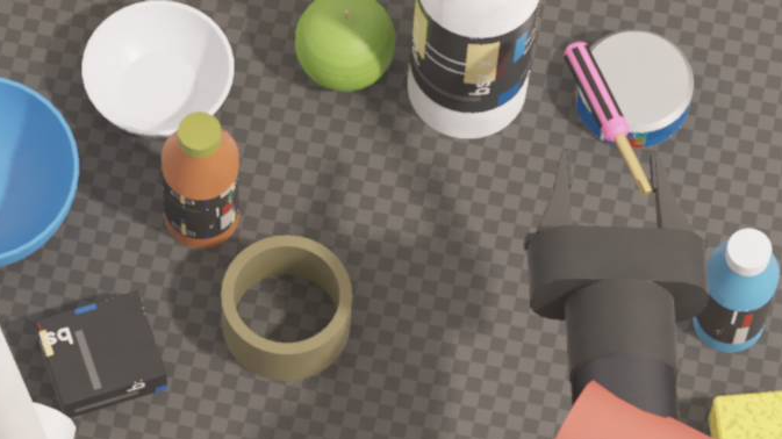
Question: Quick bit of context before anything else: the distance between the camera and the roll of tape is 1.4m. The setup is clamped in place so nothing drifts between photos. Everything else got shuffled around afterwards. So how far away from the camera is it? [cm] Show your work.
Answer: Depth ≈ 140.0 cm (from the question)
So the depth is 140.0 cm.
